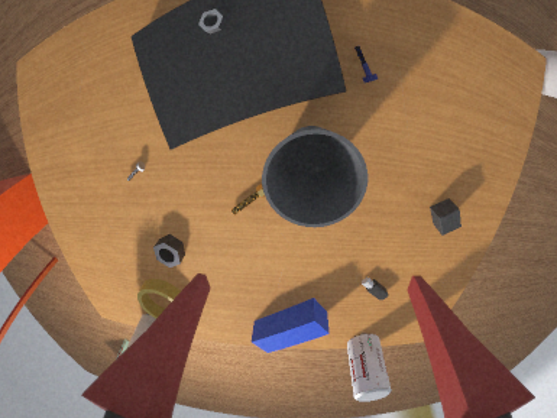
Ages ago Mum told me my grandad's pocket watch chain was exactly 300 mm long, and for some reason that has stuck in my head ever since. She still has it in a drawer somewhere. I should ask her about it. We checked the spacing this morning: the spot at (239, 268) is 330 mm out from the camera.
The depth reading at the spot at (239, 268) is 330 mm.
